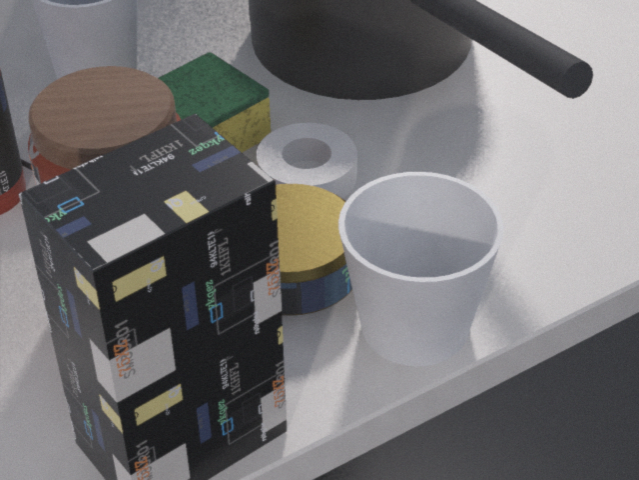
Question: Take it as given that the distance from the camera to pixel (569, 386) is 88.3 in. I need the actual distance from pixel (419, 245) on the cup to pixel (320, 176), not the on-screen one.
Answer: 4.7 in

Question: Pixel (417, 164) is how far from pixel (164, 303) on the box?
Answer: 15.4 in

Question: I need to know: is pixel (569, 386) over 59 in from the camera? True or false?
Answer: true

